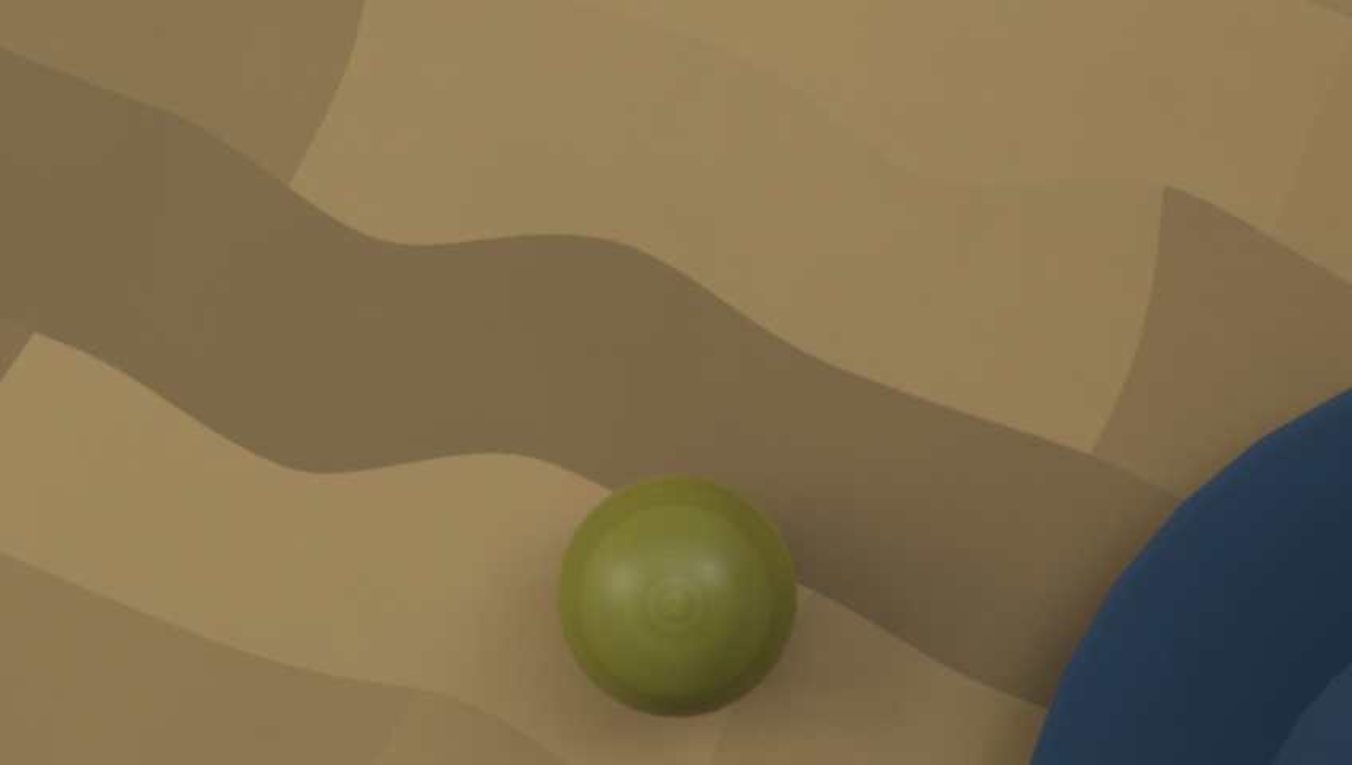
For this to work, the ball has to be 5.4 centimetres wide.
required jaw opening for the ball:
3.5 centimetres
